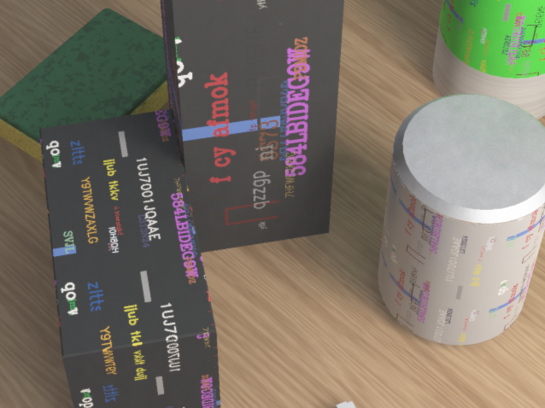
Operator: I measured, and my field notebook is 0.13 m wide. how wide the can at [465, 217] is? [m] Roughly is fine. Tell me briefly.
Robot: Around 0.07 m, I'd say.
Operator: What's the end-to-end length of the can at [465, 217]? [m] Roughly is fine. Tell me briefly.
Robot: around 0.13 m
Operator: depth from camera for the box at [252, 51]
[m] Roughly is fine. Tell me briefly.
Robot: Depth: 0.54 m.
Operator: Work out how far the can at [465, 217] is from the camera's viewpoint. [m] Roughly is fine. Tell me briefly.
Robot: Roughly 0.53 m from the viewpoint.
